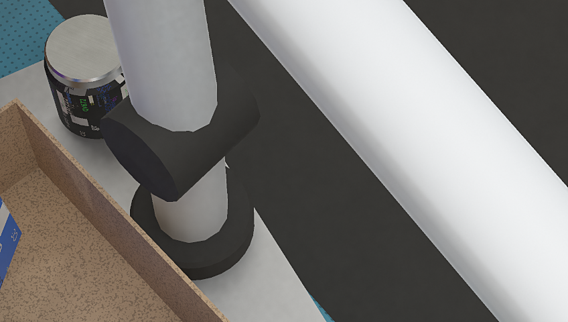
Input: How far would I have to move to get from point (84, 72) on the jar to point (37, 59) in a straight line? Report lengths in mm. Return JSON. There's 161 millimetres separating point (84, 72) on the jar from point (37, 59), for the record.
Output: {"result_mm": 161}
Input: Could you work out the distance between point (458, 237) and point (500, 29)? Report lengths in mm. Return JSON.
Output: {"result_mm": 1522}
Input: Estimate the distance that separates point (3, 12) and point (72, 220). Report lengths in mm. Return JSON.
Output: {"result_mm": 283}
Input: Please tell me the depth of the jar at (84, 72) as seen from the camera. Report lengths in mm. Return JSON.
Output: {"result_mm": 1056}
